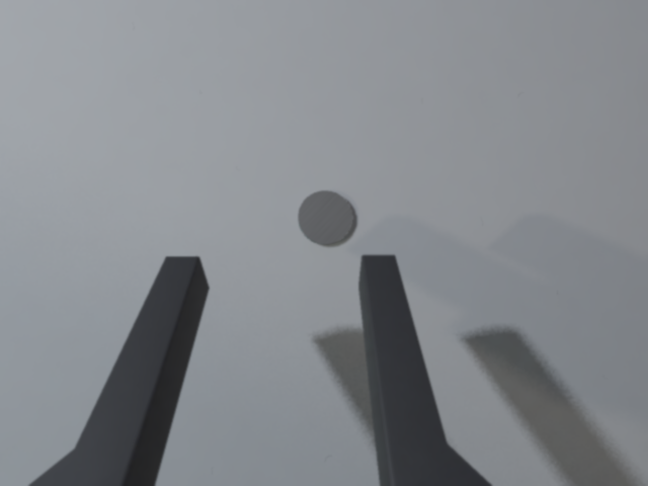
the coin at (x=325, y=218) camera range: 0.149 meters
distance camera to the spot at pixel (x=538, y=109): 0.16 meters
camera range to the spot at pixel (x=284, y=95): 0.157 meters
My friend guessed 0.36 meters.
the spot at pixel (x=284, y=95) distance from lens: 0.157 meters
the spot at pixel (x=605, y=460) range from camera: 0.143 meters
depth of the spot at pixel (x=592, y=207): 0.156 meters
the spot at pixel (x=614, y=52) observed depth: 0.165 meters
